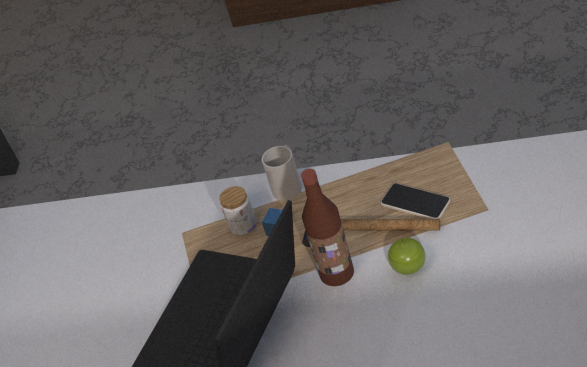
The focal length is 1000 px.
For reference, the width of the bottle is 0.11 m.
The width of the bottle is 0.11 m.
